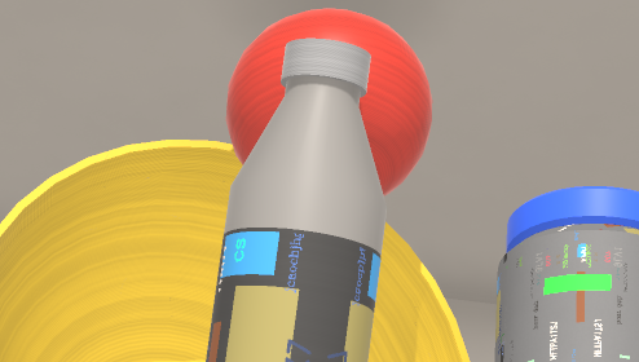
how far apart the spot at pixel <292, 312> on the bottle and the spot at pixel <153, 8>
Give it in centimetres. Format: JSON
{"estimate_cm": 19}
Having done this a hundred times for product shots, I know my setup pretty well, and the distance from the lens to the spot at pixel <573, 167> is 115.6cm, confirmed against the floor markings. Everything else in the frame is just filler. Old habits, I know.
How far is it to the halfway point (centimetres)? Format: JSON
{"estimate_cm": 57.8}
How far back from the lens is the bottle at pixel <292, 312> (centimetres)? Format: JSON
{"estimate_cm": 93.4}
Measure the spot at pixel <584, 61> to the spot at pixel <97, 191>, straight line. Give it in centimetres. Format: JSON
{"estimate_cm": 20.4}
